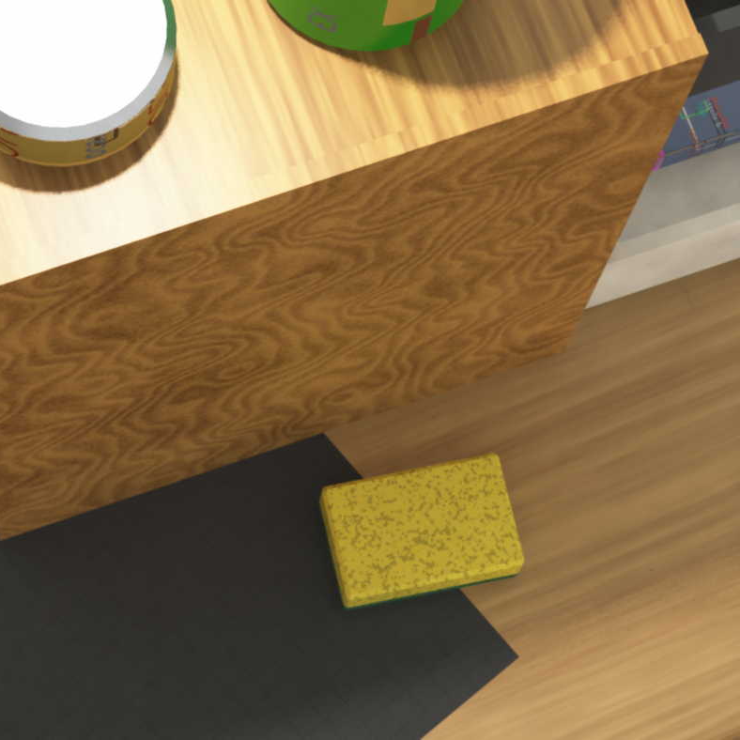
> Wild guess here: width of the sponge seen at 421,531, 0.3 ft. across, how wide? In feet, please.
0.2
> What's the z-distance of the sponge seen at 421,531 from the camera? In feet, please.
5.1
